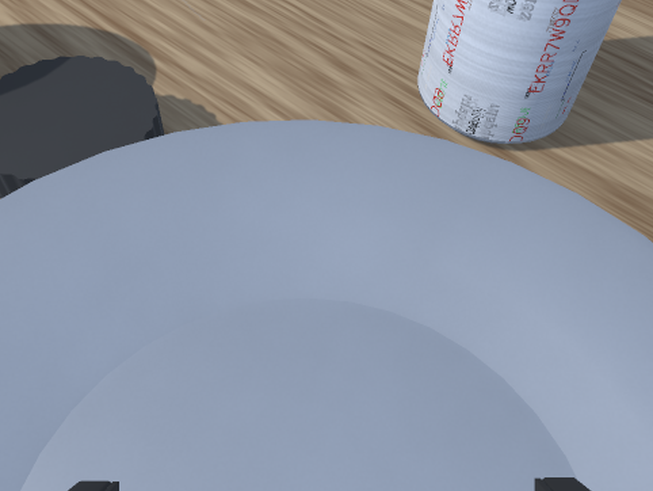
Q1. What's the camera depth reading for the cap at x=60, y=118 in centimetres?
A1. Roughly 18.3 centimetres.

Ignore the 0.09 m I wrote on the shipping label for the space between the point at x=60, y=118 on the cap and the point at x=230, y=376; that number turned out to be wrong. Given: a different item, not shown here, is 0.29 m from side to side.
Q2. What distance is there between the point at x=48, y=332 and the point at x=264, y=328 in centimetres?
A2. Roughly 5.2 centimetres.

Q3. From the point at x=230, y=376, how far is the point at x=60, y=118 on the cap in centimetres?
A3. Roughly 9.2 centimetres.

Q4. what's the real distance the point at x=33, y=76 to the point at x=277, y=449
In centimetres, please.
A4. Roughly 13.5 centimetres.

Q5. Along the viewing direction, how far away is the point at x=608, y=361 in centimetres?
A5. Roughly 15.1 centimetres.

